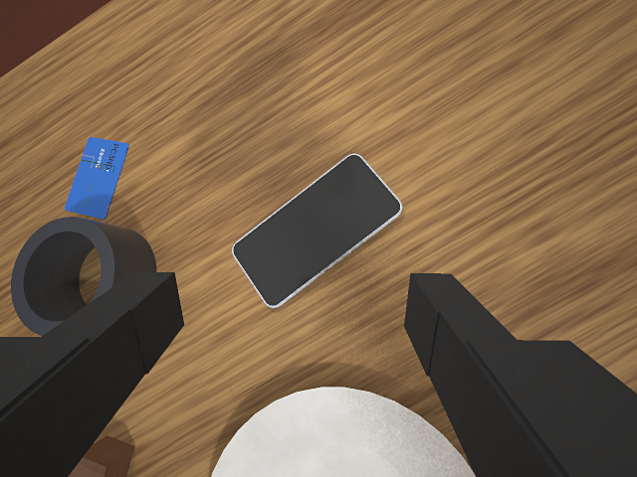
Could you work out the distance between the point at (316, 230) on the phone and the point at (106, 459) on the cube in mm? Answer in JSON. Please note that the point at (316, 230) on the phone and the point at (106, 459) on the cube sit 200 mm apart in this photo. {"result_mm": 200}
